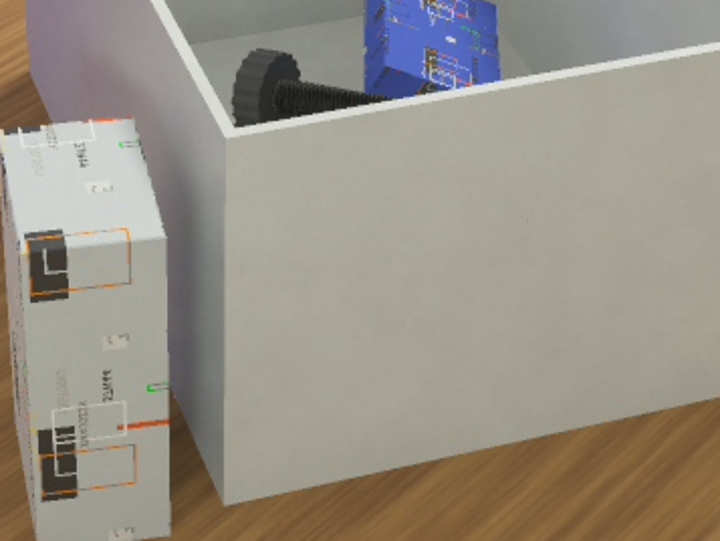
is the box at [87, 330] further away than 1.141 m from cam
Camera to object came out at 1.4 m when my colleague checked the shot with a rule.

Yes.

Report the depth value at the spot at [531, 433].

~1.605 m.

